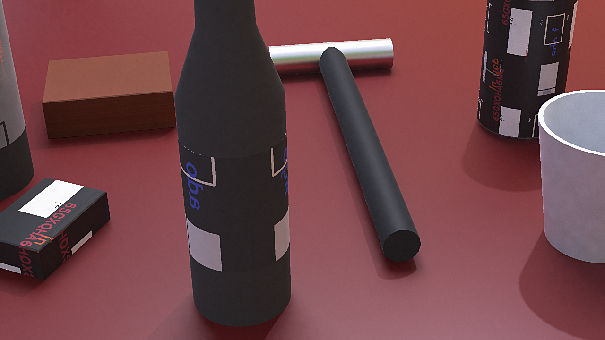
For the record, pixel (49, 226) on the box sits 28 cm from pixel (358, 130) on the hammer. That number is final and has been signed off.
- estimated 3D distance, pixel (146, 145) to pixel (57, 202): 15 cm
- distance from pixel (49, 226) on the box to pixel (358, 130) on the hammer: 28 cm
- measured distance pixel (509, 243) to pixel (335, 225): 13.8 cm
